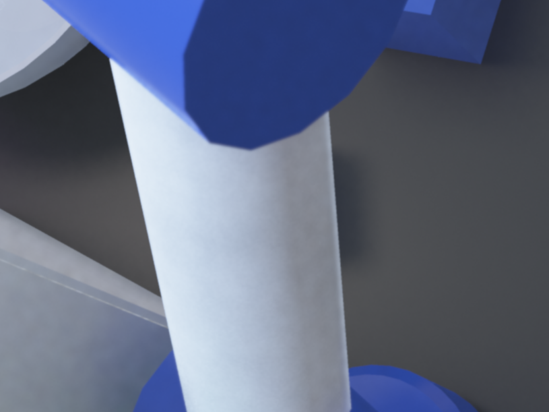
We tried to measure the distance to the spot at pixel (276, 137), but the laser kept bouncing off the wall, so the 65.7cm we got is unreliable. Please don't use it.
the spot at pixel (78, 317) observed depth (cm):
48.8
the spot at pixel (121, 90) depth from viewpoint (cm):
35
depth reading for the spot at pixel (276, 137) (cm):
33.2
